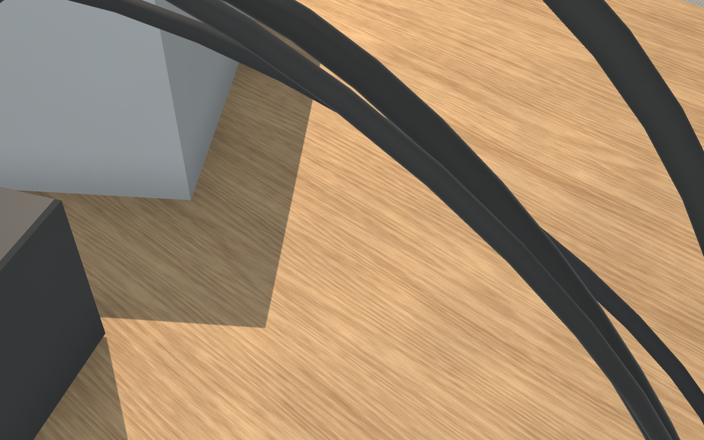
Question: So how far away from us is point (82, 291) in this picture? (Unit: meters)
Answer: I'd say 0.411 m.

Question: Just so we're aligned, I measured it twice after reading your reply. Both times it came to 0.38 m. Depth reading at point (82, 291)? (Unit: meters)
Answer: 0.38 m.

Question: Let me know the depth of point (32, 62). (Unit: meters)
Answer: The camera is 0.431 m from point (32, 62).

